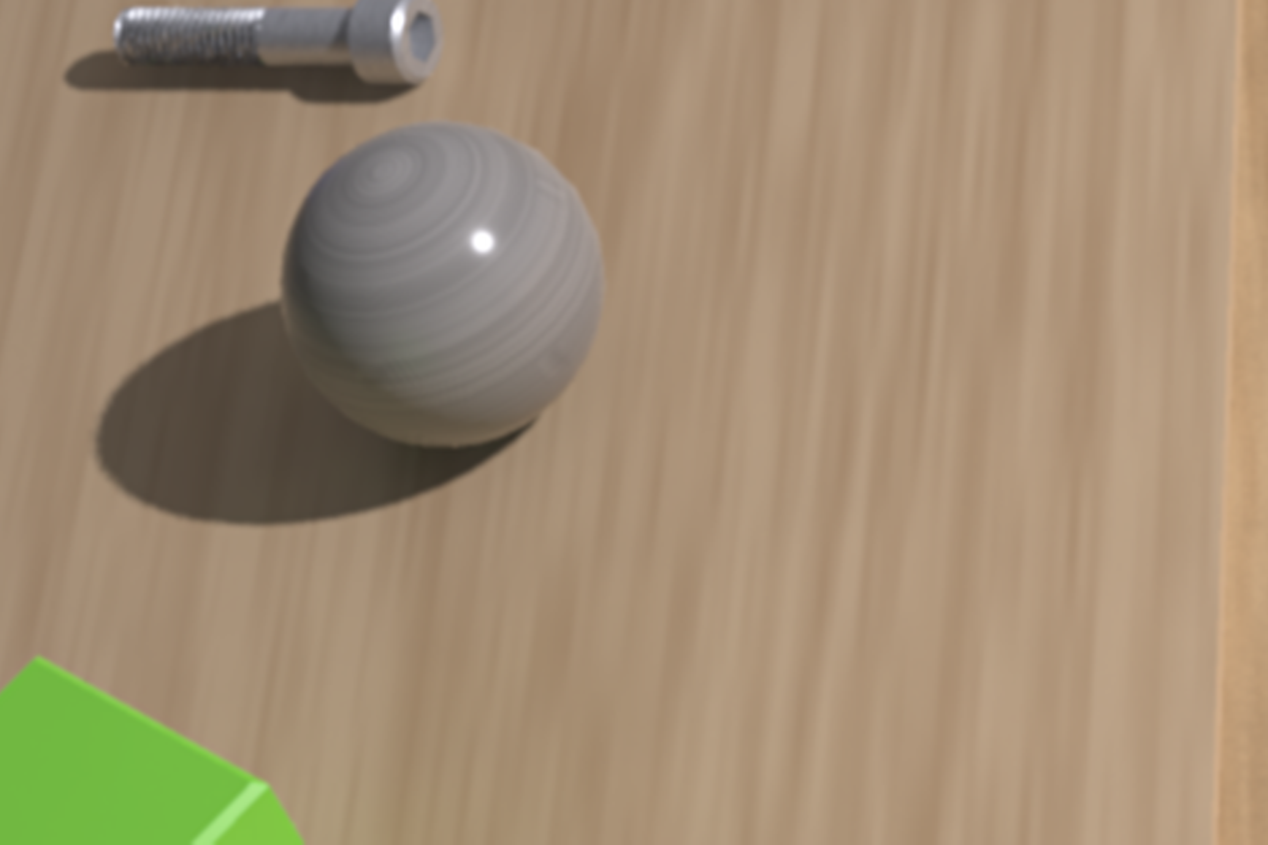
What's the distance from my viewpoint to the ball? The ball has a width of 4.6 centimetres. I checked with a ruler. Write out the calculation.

Real span ~ 4.6 cm (as stated)
Opposite edges: (298, 212), (586, 356)
Apparent span = sqrt((586 - 298)**2 + (356 - 212)**2) = 322 px
Focal length ~ 6710 px
Distance = focal length * real span / apparent span = 6710 * 4.6 / 322 = 95.9 cm
